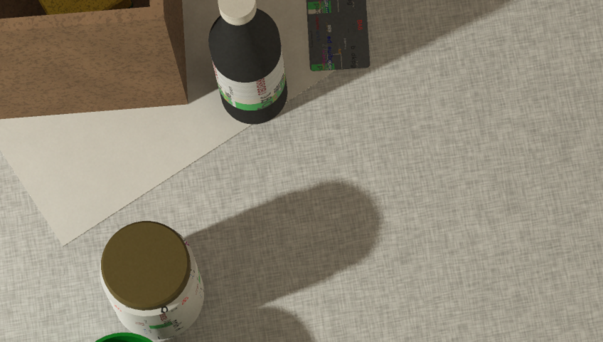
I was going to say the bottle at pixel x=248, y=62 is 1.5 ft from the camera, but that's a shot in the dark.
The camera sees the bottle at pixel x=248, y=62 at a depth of 6.3 ft.
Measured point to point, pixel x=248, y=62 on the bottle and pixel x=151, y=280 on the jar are 0.6 ft apart.
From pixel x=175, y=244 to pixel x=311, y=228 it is 0.5 ft.
